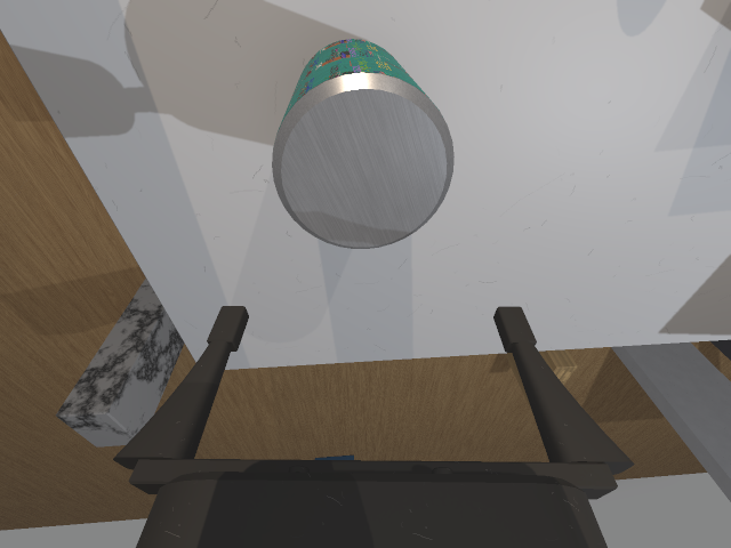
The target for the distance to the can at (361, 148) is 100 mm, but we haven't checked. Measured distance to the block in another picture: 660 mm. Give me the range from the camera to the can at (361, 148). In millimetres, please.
123
